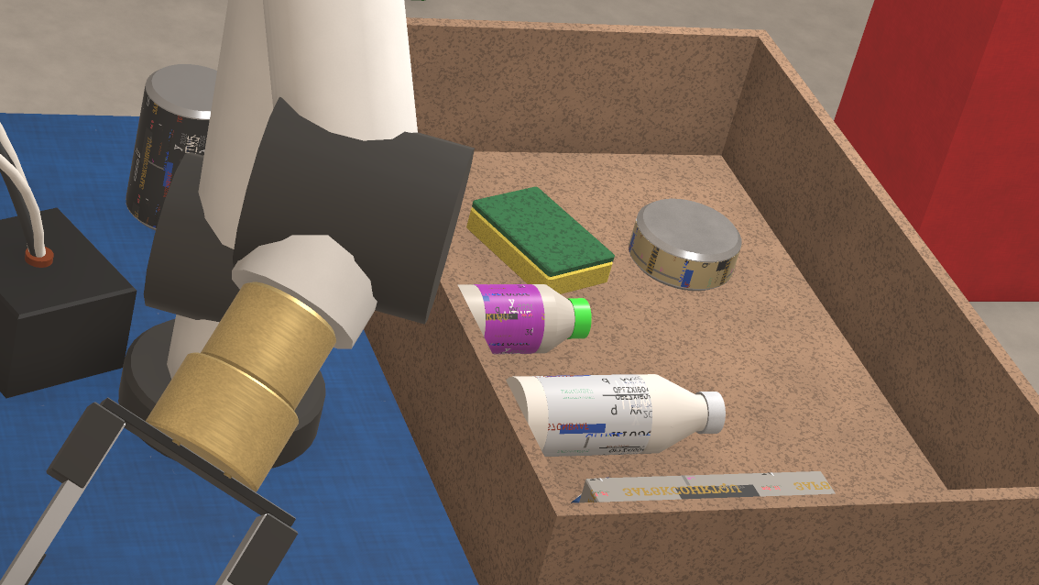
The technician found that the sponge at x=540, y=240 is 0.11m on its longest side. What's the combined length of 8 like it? Going by the figure you gave, it's 0.88m.
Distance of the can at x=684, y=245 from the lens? It's 2.12m away.
